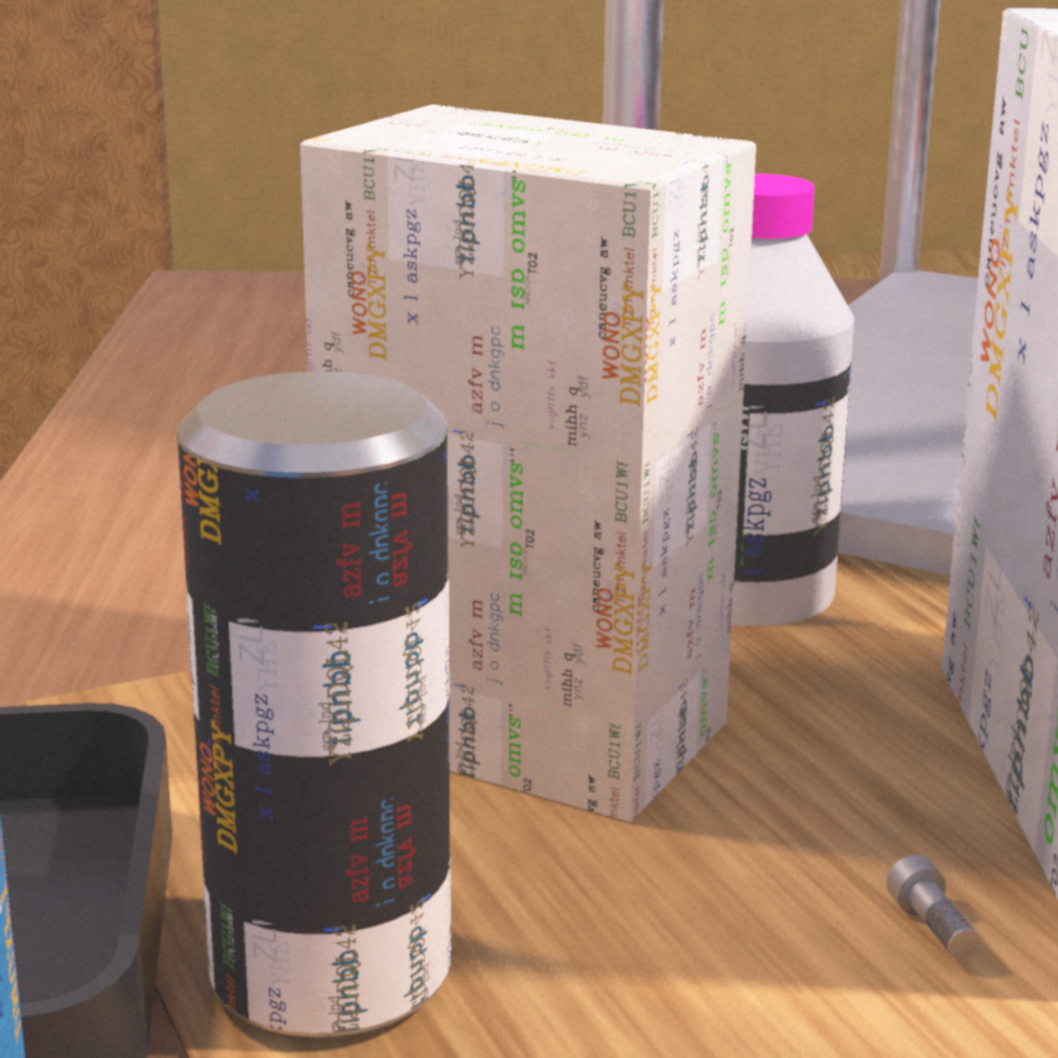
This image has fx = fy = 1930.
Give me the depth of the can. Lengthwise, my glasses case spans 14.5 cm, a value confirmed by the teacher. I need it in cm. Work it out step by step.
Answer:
Real span ≈ 13.9 cm
Edge pixels: (311, 371), (318, 1039)
Span in the image = sqrt((318 - 311)^2 + (1039 - 371)^2) = 668 px
Depth = focal length * real span / span in the image = 1930 * 13.9 / 668 = 40.2 cm
